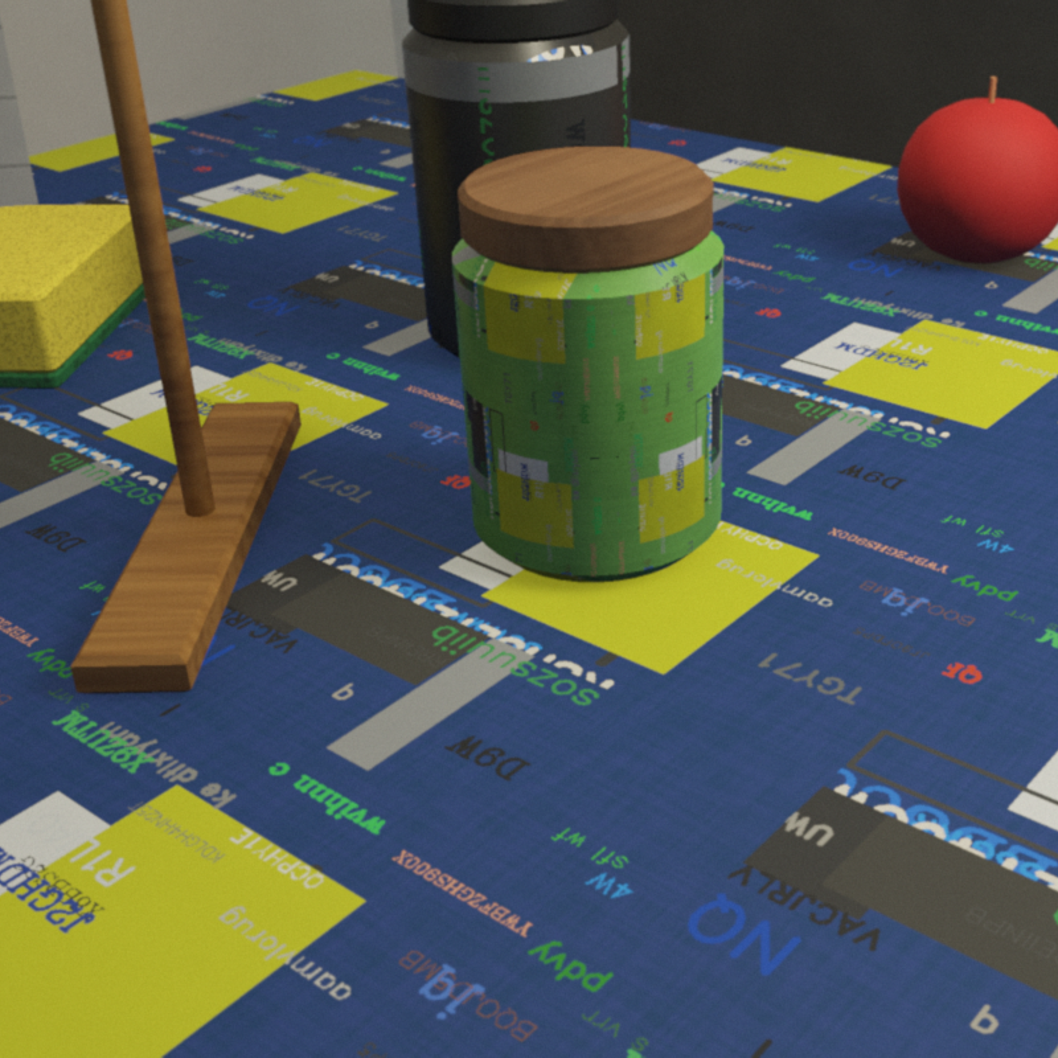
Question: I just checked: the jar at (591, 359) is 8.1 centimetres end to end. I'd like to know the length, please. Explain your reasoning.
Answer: True size ≈ 8.1 cm (from the question)
No estimate is needed, so the answer is 8.1 cm.
